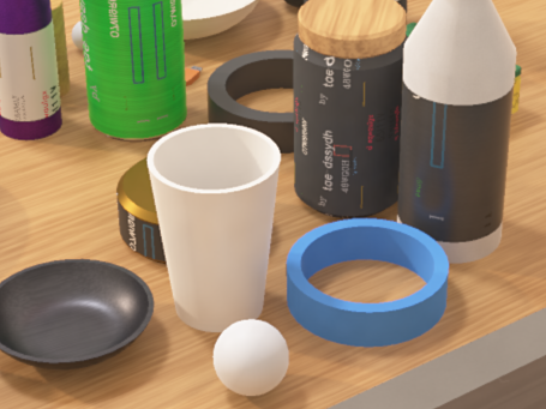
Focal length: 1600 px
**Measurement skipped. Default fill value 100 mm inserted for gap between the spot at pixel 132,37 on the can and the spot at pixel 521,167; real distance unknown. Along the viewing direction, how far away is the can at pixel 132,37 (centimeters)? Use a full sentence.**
The scene depth at the can at pixel 132,37 is 101.8 cm.

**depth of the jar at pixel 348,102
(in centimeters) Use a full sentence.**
The range from the camera to the jar at pixel 348,102 is 93.4 cm.

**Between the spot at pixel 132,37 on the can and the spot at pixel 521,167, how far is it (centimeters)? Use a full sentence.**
From the spot at pixel 132,37 on the can to the spot at pixel 521,167 it is 26.3 cm.

